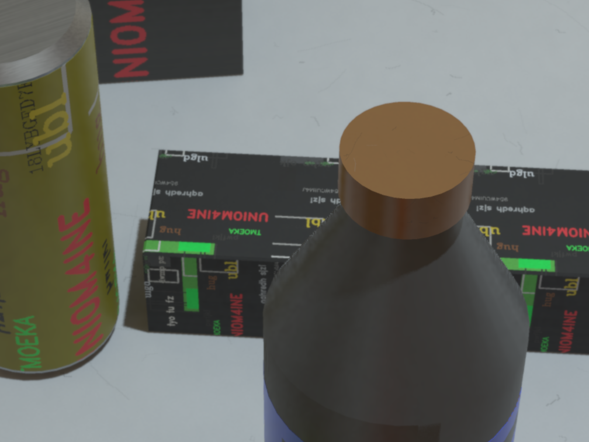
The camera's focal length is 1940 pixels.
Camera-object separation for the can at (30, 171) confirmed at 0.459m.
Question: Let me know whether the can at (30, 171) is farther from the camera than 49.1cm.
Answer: no

